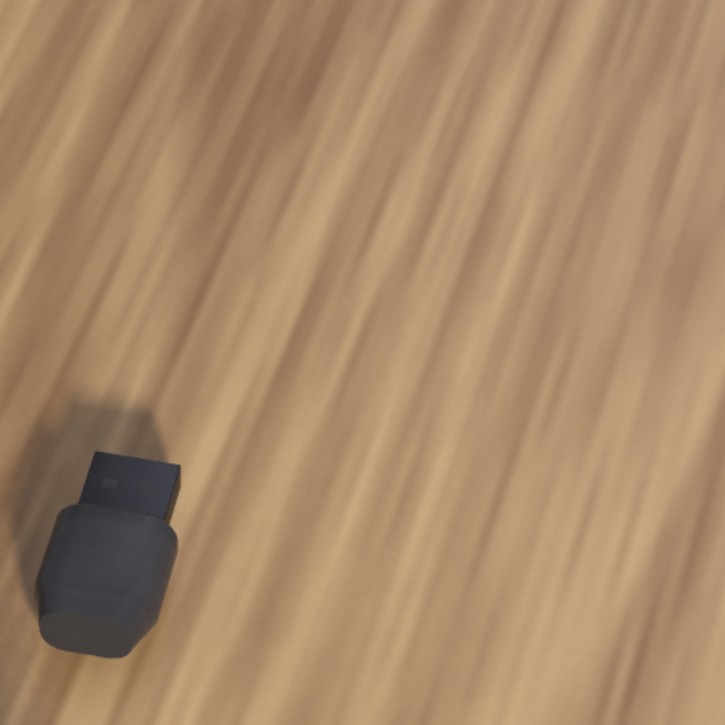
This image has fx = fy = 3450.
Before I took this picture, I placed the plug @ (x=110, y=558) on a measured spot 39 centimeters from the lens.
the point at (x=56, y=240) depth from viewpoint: 44 centimeters
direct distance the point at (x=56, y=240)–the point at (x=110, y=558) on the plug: 6 centimeters
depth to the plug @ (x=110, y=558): 39 centimeters
